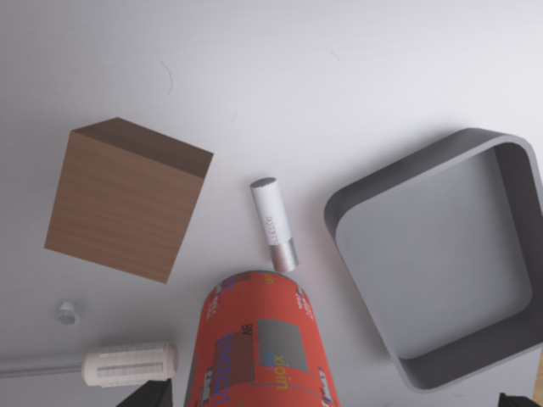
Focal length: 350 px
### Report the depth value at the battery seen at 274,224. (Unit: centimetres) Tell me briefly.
That's 18 centimetres.

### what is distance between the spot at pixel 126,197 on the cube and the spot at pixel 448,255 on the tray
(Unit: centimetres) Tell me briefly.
Straight line: 18 centimetres.

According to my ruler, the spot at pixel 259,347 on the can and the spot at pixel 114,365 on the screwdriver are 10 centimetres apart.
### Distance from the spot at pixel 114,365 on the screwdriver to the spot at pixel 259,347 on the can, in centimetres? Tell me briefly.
It's 10 centimetres.

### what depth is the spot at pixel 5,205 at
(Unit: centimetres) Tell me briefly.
That's 17 centimetres.

